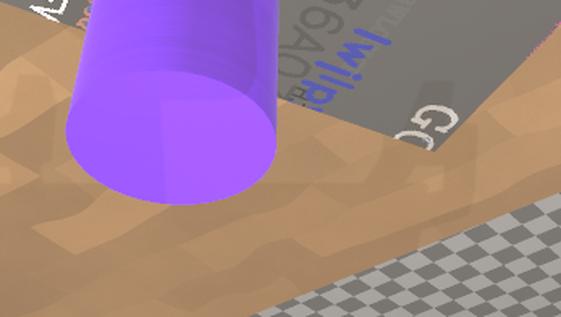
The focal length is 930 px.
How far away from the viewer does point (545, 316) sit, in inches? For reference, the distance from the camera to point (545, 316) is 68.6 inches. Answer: 68.6 inches
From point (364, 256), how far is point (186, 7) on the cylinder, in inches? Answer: approx. 8.3 inches
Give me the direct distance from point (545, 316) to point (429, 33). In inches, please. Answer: approx. 63.3 inches
